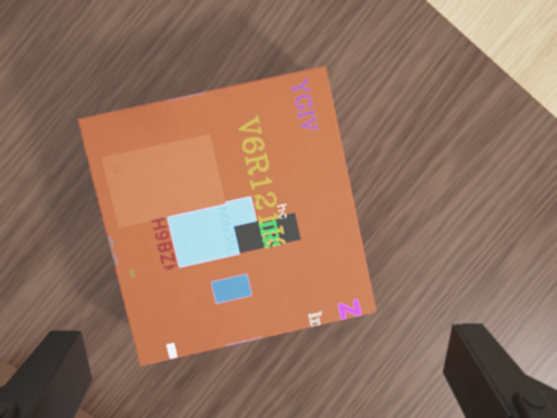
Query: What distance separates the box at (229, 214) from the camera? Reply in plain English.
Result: Approximately 21.2 cm.
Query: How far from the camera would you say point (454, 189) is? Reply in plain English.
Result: Close to 25 cm.
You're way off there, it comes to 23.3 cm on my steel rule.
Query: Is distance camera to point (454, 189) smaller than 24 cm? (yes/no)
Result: yes
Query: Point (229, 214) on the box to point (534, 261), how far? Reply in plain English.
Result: It comes to 17.2 cm.
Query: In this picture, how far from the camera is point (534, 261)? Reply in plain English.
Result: 23.8 cm.
